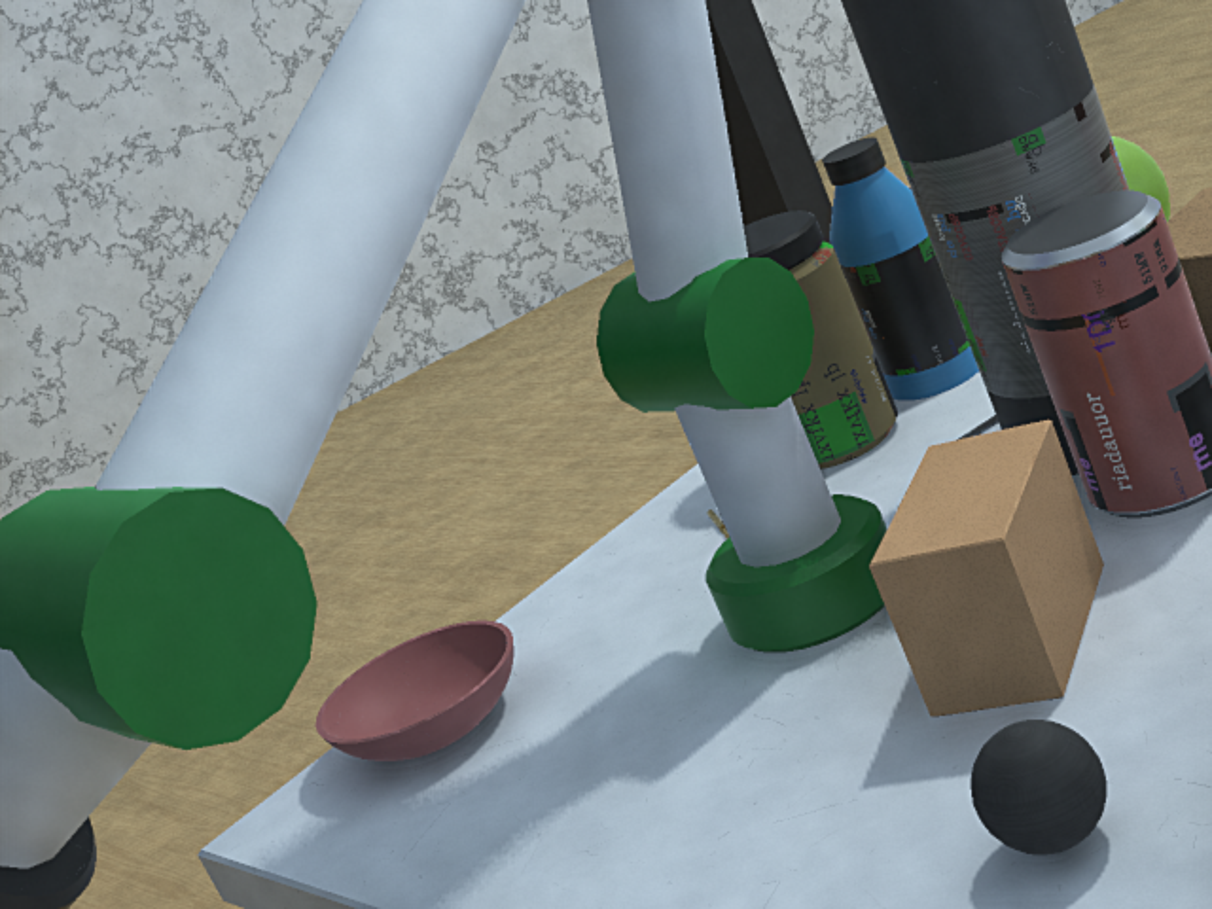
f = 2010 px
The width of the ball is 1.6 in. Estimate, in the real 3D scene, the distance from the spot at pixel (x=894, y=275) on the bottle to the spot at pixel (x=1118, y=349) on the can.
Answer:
9.3 in.
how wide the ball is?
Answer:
1.6 in.
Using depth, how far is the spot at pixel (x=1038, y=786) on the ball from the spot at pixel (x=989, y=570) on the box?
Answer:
4.2 in.
